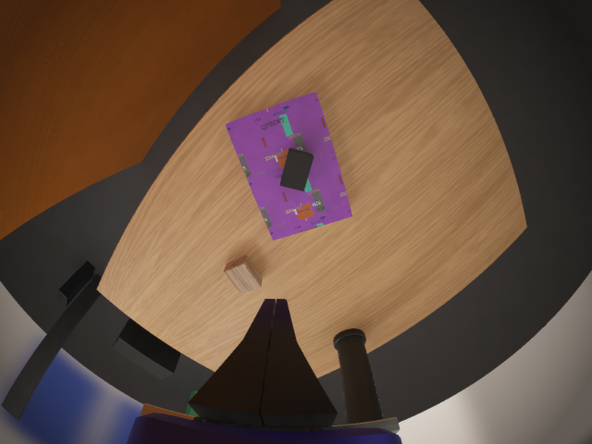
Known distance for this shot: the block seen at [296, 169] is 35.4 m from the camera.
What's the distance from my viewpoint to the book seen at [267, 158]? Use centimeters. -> 37.6 centimetres
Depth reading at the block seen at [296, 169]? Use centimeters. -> About 35.4 centimetres, going by the photo. Is 35.4 m a typo?
